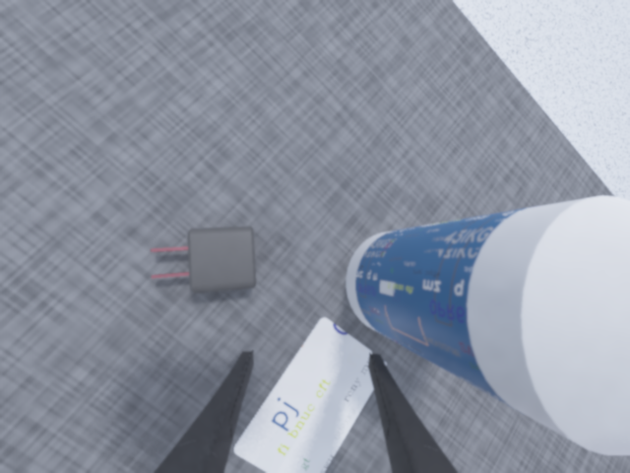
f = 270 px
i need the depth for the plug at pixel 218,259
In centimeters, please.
13.2 cm
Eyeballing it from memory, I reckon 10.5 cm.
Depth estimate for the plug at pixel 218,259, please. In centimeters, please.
13.2 cm
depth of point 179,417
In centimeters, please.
14.3 cm
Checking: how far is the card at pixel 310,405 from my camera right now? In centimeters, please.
16 cm
